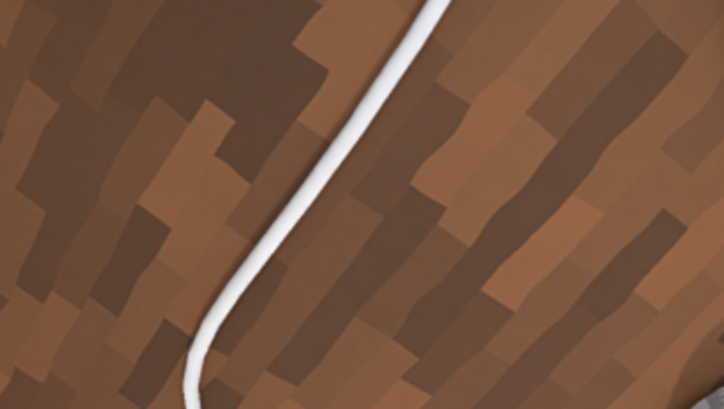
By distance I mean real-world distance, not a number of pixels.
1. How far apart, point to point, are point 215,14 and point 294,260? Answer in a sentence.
It comes to 7.7 cm.
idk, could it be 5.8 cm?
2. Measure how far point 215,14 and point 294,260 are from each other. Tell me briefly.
Straight line: 7.7 cm.
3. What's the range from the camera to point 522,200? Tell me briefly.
Roughly 21.7 cm from the viewpoint.
